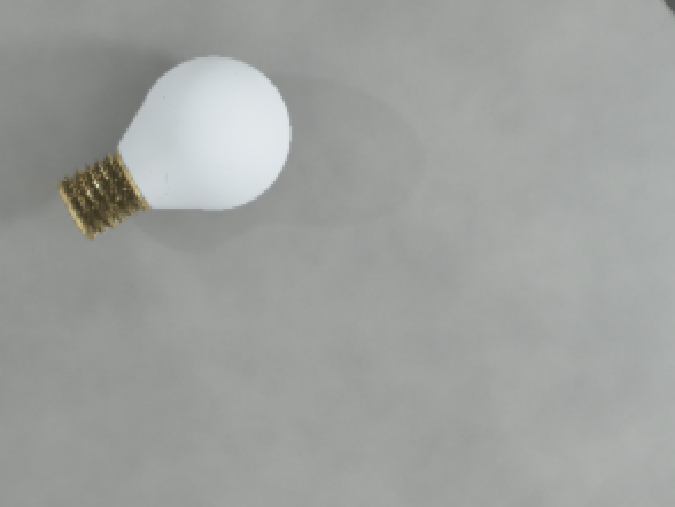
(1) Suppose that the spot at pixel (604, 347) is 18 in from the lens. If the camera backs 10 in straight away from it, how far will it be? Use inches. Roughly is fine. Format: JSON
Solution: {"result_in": 28}
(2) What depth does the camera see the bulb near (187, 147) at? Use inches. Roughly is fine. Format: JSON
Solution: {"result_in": 15}
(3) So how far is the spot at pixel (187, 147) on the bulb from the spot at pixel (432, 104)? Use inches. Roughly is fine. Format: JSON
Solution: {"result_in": 4}
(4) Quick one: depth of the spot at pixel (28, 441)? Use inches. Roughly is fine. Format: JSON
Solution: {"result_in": 17}
